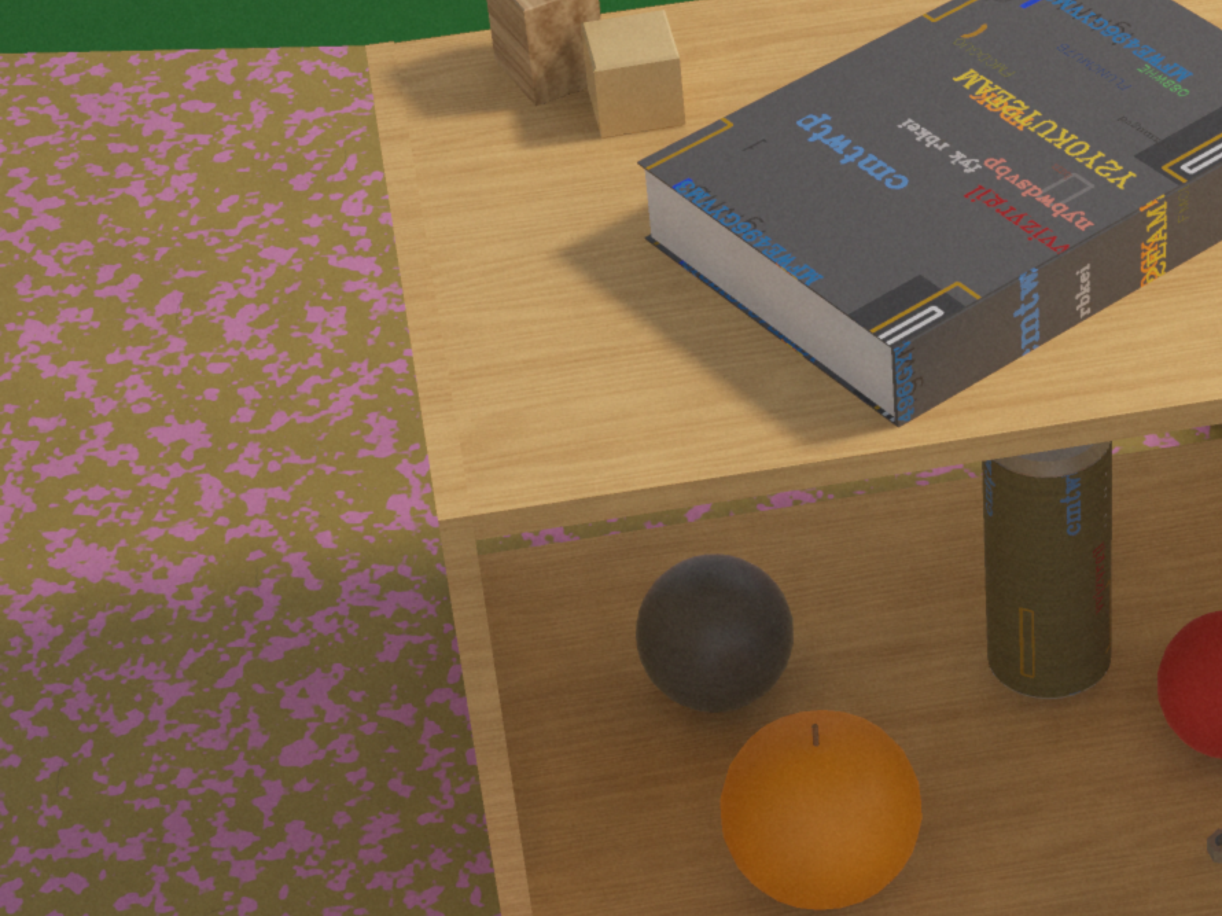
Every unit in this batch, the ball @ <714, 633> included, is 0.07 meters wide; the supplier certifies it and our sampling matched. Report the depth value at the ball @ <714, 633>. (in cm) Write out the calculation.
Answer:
True span ≈ 7.0 cm (from the question)
Endpoints: (636, 633), (792, 633)
Apparent span = 792 − 636 = 156 px
Focal length ≈ 3700 px
Depth = focal length × true span / apparent span = 3700 × 7.0 / 156 = 166.0 cm
